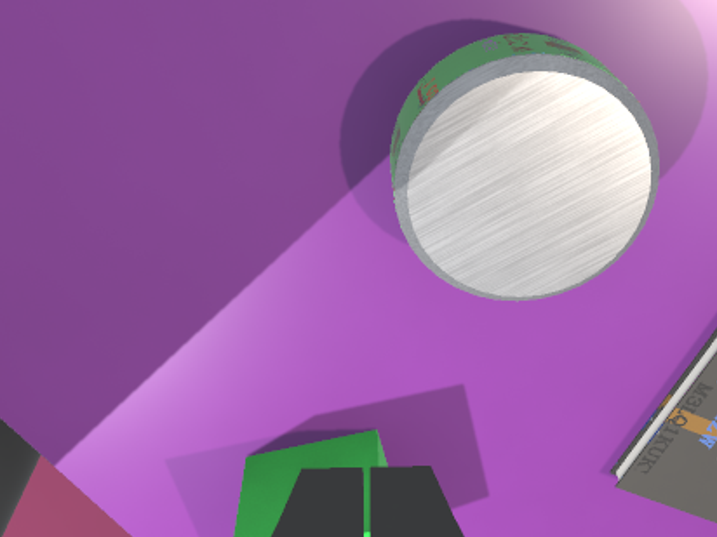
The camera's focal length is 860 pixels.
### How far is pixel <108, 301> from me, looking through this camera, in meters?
Approximately 0.324m.

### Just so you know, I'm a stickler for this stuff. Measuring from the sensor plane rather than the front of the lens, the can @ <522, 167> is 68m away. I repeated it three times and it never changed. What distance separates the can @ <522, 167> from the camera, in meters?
About 0.262m, going by the photo. Is 68m a typo?

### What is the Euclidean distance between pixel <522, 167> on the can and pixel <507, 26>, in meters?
Approximately 0.05m.

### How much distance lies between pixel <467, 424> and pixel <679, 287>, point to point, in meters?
Approximately 0.102m.

